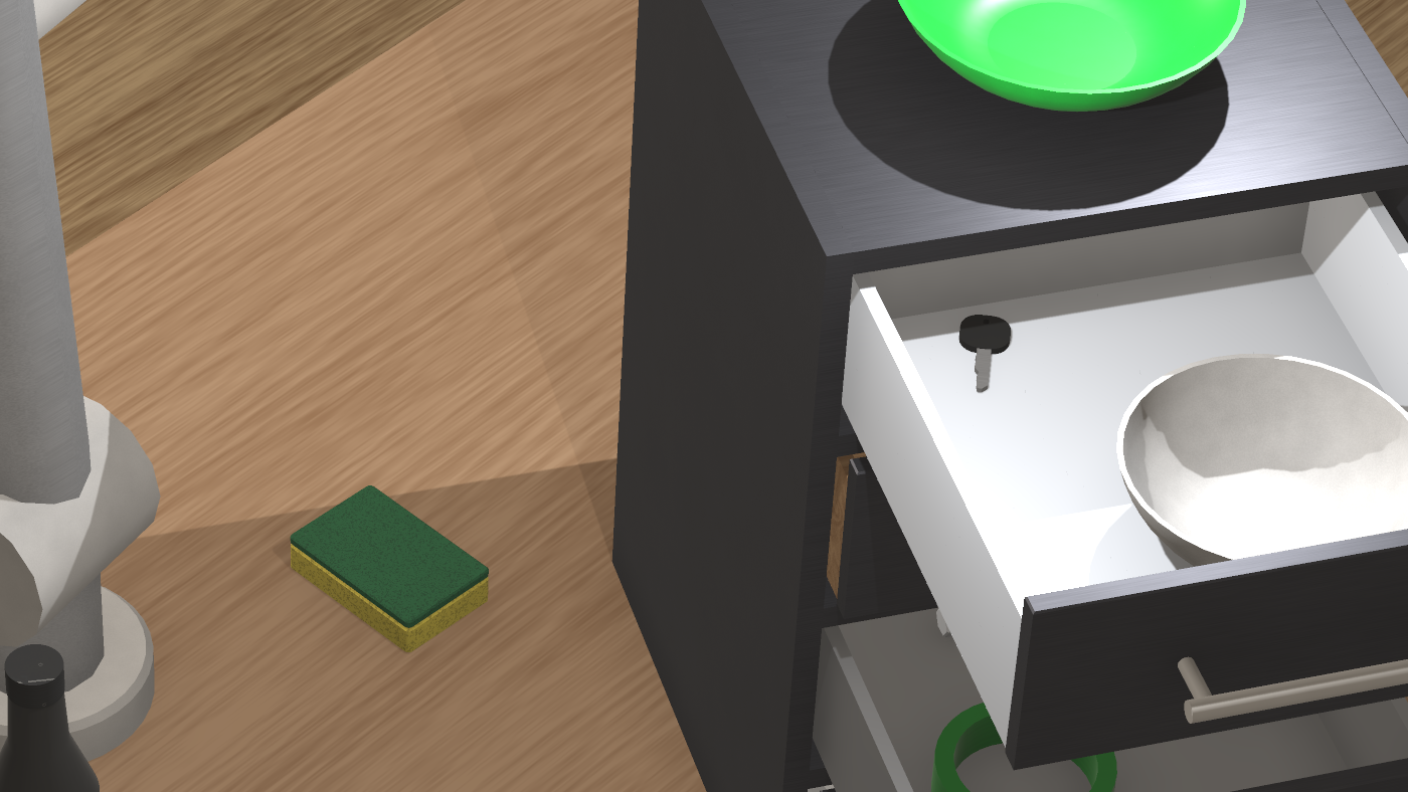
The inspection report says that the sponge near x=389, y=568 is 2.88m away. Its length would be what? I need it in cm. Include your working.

Distance from the camera = 288.0 cm (from the question)
Edge pixels: (319, 516), (459, 619)
Apparent size = √((459 - 319)² + (619 - 516)²) = 174 px
Focal length ≈ 4920 px
True size = distance from the camera · apparent size / focal length = 288.0 · 174 / 4920 = 10.2 cm
